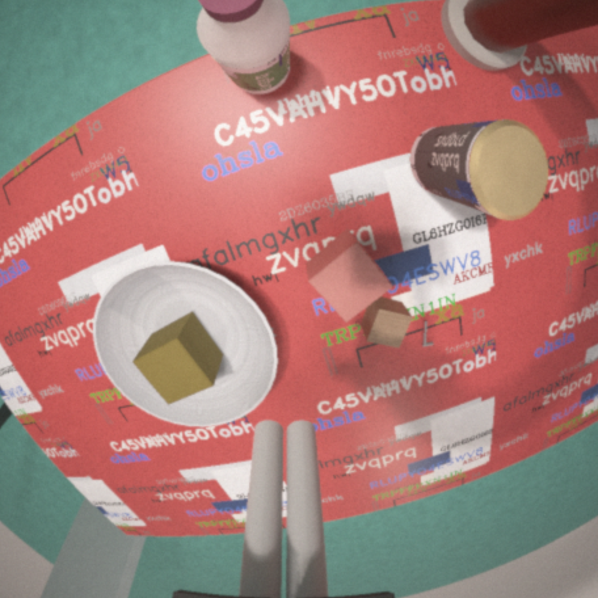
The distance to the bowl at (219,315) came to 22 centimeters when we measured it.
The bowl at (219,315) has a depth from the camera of 22 centimeters.
